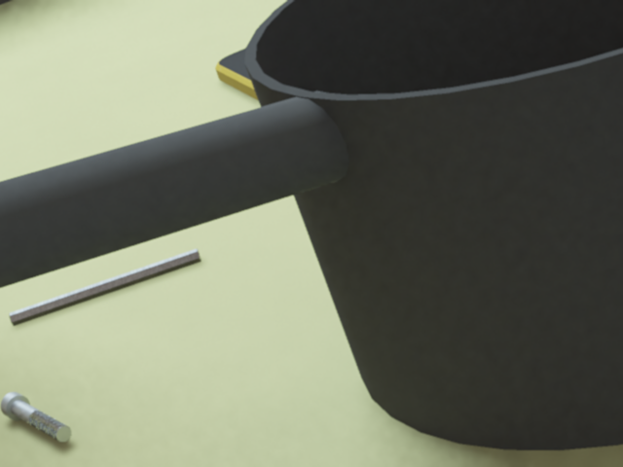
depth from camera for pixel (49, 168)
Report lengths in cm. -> Measured from the camera, pixel (49, 168) is 41 cm away.
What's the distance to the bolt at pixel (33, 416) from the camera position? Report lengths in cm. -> The range from the camera to the bolt at pixel (33, 416) is 54.5 cm.
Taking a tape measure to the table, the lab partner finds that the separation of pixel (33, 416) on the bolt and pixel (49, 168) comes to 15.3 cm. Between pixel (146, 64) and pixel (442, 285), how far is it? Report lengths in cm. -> In the real scene, pixel (442, 285) and pixel (146, 64) are separated by 46.2 cm, point to point.
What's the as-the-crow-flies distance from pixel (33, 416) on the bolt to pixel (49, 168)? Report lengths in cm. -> The 3D distance between pixel (33, 416) on the bolt and pixel (49, 168) comes to 15.3 cm.
